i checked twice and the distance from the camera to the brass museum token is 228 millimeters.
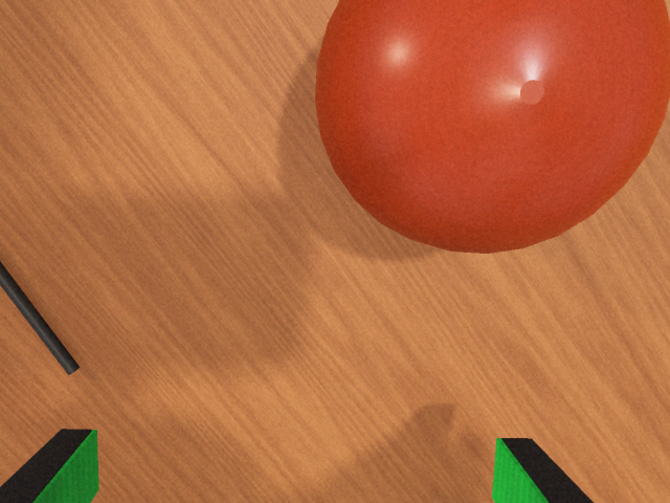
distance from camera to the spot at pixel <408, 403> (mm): 147
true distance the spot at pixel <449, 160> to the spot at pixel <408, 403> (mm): 90
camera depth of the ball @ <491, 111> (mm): 70
